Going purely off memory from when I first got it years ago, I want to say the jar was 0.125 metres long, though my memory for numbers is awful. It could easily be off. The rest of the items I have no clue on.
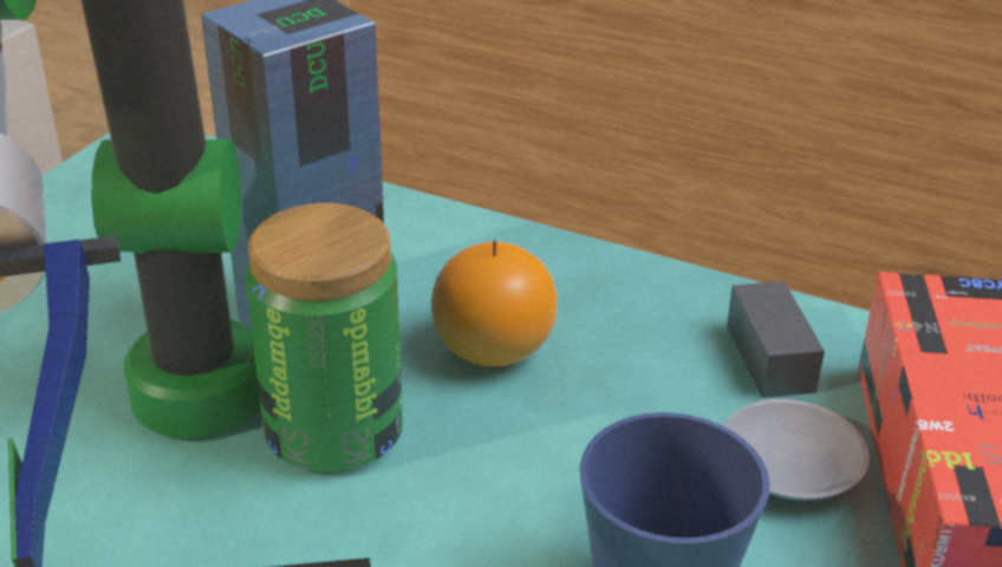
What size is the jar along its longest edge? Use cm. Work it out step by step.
Depth ~ 68.6 cm
Edge pixels: (319, 203), (329, 471)
Span in pixels = sqrt((329 - 319)**2 + (471 - 203)**2) = 268 px
Focal length ~ 1310 px
Real span = depth * span in pixels / focal length = 68.6 * 268 / 1310 = 14.0 cm
